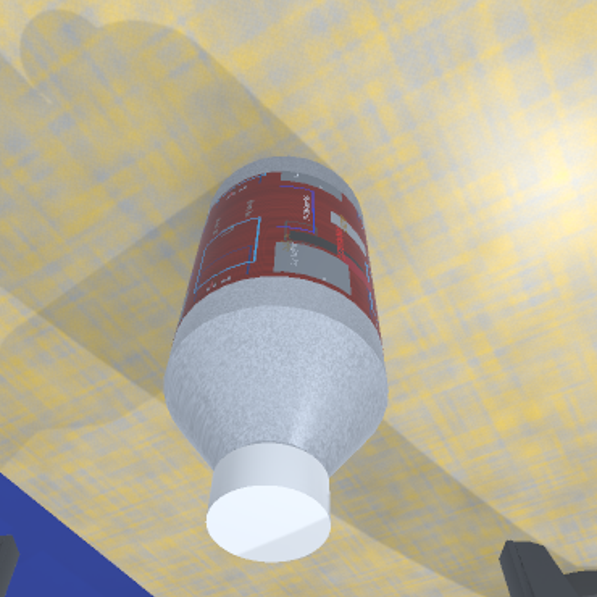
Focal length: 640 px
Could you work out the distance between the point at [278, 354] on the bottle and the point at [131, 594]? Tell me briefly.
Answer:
From the point at [278, 354] on the bottle to the point at [131, 594] it is 173.9 cm.
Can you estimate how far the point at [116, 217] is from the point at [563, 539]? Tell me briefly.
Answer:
Straight-line distance, the point at [563, 539] to the point at [116, 217]: 32.3 cm.
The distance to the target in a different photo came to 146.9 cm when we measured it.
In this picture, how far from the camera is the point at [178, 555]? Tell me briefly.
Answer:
Relative to the camera, the point at [178, 555] sits at a depth of 40.6 cm.
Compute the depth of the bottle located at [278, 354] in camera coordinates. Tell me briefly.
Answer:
The bottle located at [278, 354] sits 16.5 cm from the camera.
